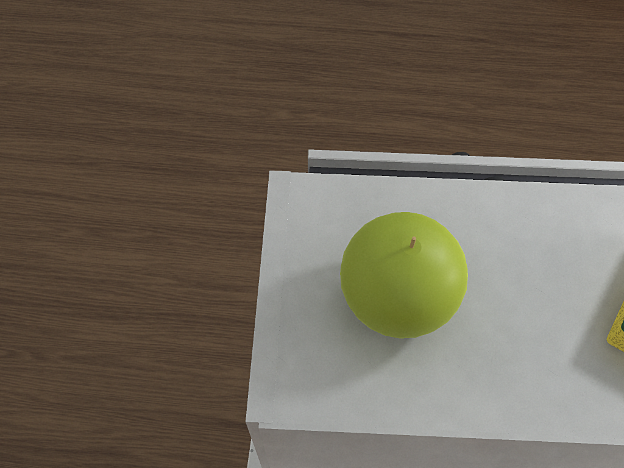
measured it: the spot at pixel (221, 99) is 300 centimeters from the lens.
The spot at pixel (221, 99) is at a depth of 300 centimeters.
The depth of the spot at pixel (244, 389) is 229 centimeters.
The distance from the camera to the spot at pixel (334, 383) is 55.4 centimeters.
